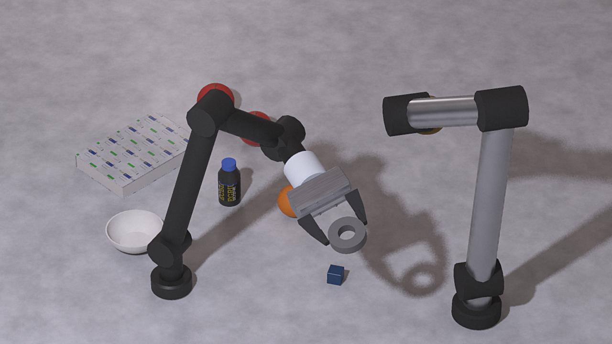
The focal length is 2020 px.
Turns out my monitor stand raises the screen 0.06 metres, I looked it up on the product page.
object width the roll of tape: 0.07 metres.
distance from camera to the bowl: 4.12 metres.
